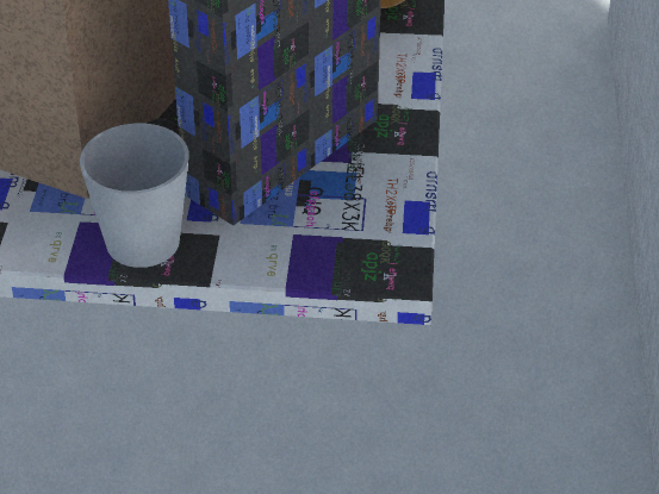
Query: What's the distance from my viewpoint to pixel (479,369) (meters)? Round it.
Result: 2.22 meters
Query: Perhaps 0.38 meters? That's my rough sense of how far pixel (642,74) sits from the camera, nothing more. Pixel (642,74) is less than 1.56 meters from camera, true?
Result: no
